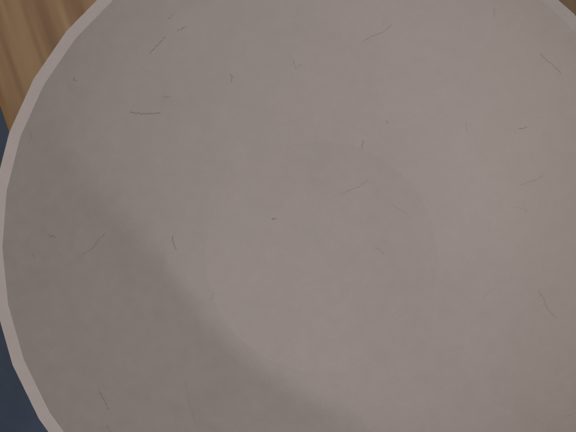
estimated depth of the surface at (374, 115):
14.6 inches
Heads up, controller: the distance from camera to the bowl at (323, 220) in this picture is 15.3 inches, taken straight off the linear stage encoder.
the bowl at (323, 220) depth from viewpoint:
15.3 inches
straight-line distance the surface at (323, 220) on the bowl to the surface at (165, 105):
2.4 inches
